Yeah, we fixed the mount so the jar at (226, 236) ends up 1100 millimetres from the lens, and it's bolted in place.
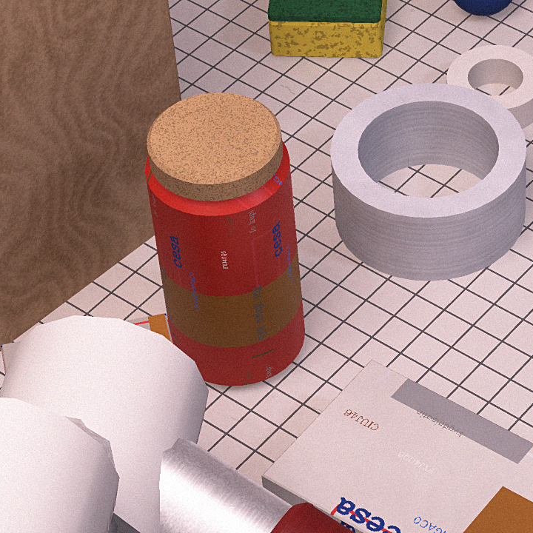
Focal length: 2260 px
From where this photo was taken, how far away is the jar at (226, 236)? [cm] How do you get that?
Depth ~ 110.0 cm (as stated)
There's nothing to calculate: the depth is 110.0 cm.
